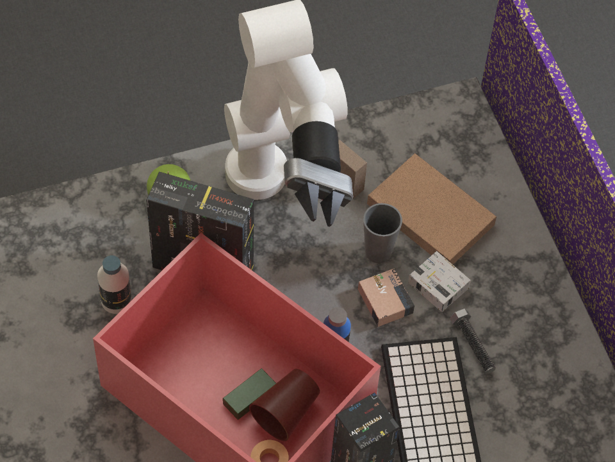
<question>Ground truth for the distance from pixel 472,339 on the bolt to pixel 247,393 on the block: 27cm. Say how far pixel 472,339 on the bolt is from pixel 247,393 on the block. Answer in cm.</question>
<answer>27cm</answer>
